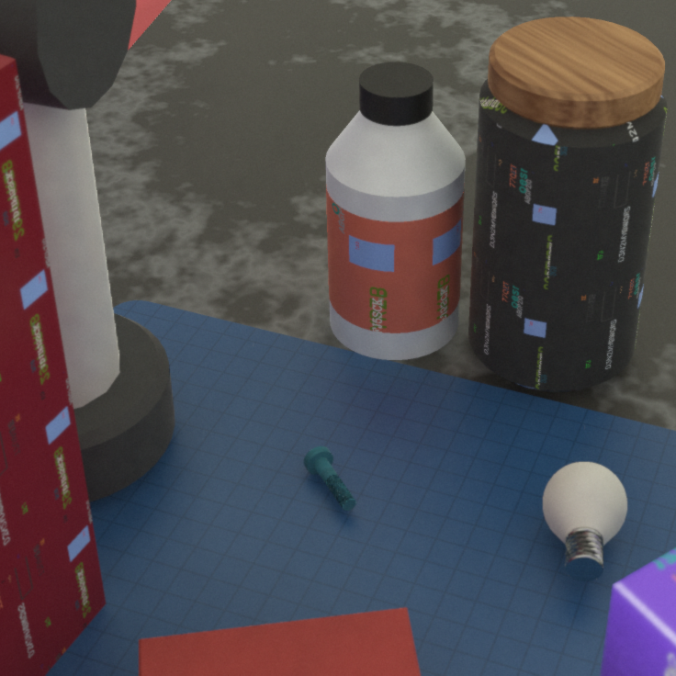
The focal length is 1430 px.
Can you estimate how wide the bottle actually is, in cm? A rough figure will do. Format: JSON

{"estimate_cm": 6}

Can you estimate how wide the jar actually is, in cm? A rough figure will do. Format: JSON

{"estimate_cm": 7}

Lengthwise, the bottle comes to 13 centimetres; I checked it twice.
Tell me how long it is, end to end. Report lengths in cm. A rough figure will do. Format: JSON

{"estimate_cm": 13}

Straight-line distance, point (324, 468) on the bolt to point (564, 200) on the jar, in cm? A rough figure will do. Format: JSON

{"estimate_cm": 14}

